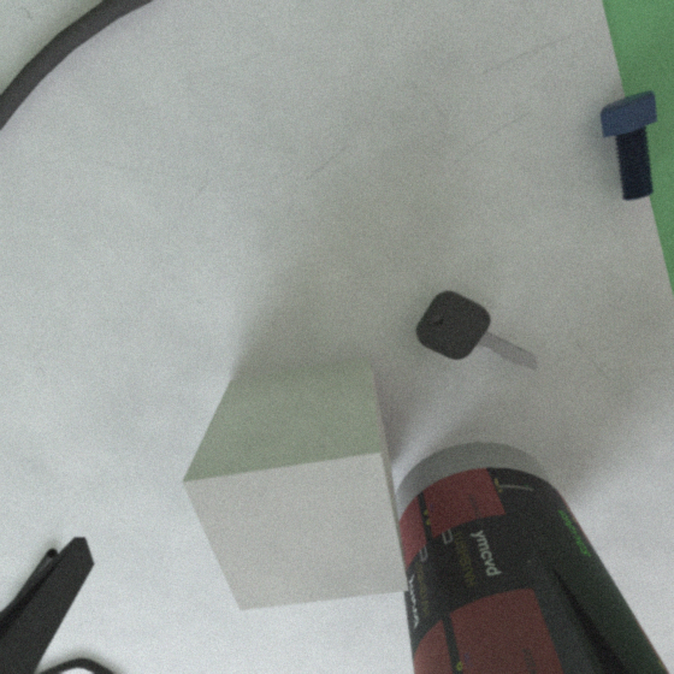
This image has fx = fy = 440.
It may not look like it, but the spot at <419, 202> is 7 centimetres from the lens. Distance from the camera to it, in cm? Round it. That's given as 7 centimetres.
